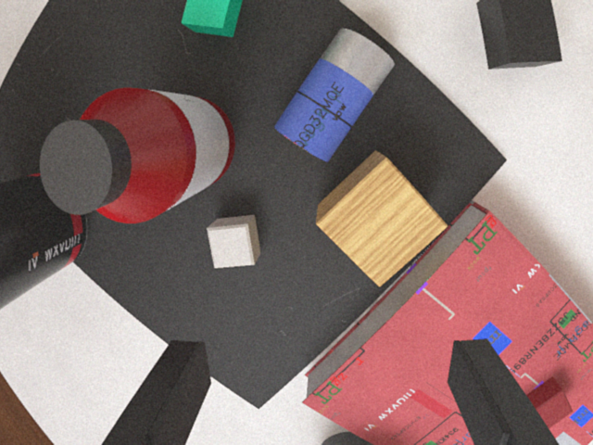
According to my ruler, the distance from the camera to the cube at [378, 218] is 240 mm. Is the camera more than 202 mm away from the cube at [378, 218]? yes
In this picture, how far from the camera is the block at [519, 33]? 221 mm
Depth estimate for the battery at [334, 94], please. 238 mm
